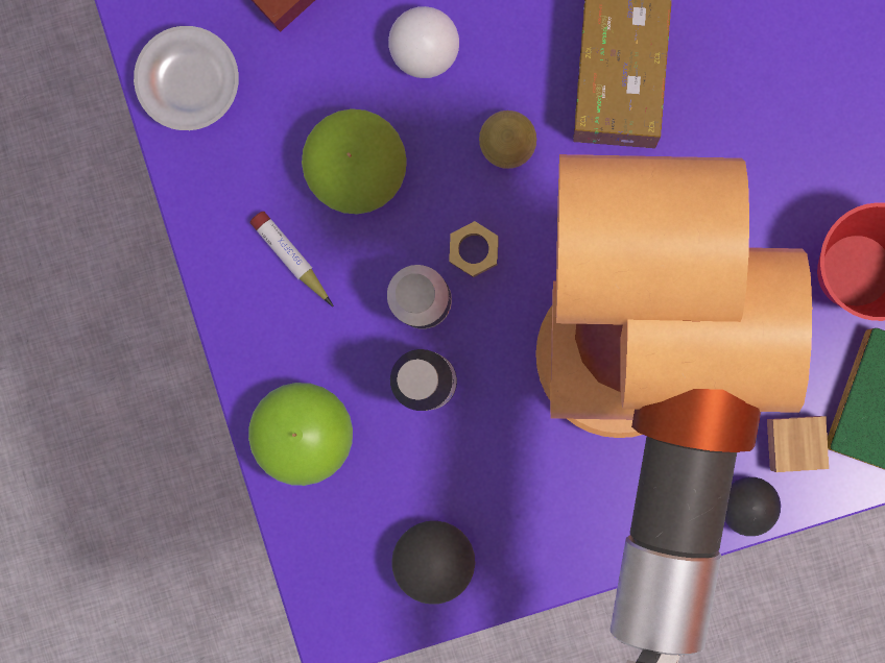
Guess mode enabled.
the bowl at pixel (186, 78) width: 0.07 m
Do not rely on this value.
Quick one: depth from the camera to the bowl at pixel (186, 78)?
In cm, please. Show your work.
True size ≈ 8.4 cm
Edges: (134, 78), (238, 78)
Size in pixels = 238 - 134 = 104 px
Focal length ≈ 1980 px
Distance from the camera = focal length × true size / size in pixels = 1980 × 8.4 / 104 = 159.9 cm
